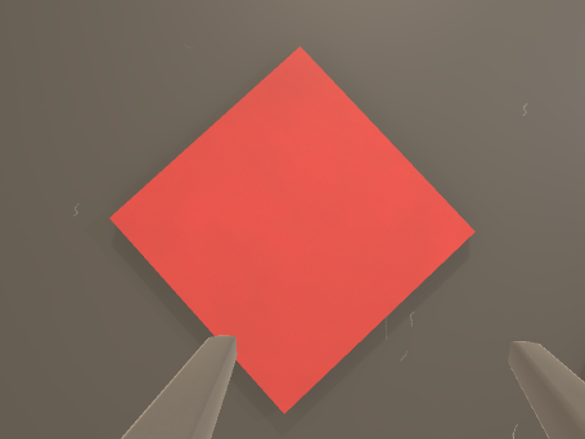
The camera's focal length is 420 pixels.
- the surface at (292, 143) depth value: 6 inches.
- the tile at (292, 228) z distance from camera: 6 inches.
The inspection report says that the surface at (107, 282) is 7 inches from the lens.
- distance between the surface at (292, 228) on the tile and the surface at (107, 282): 3 inches.
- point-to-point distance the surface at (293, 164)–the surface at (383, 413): 4 inches.
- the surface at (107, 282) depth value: 7 inches.
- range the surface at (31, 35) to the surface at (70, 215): 3 inches.
